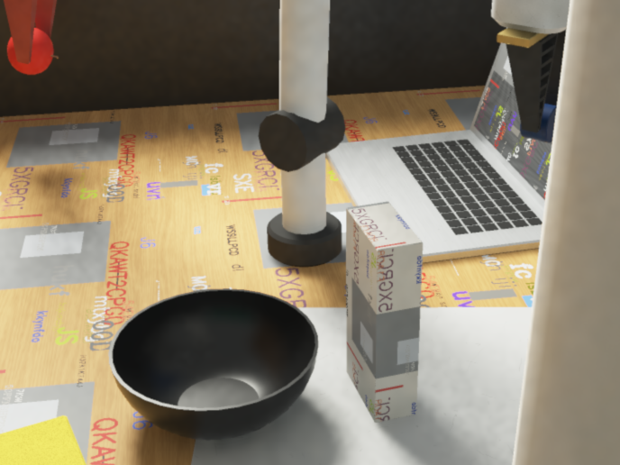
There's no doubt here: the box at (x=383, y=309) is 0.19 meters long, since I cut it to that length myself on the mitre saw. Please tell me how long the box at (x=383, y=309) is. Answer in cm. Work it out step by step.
Physical size = 19.0 cm (given)
No estimate is needed, so the answer is 19.0 cm.
